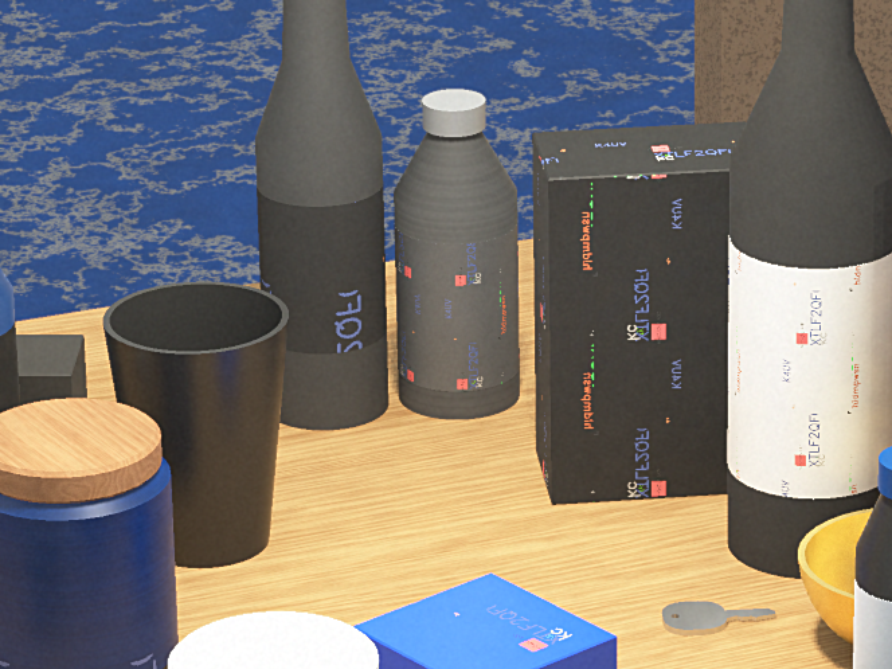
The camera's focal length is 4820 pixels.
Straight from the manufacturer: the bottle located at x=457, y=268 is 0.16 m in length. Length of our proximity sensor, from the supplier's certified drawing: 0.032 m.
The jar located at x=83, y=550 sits 2.02 m from the camera.
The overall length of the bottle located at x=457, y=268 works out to 0.16 m.
